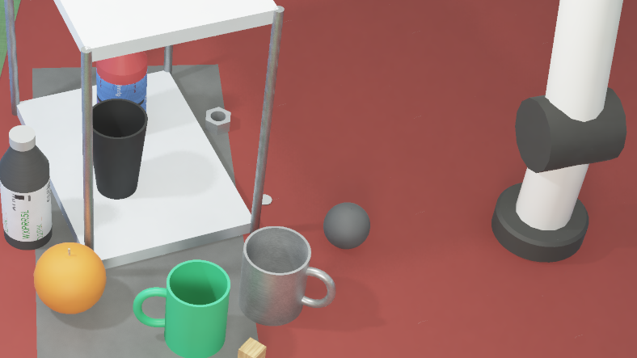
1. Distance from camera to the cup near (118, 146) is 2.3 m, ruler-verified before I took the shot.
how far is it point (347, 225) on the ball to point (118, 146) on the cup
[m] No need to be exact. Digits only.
0.4
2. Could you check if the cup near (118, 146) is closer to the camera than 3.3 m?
Yes
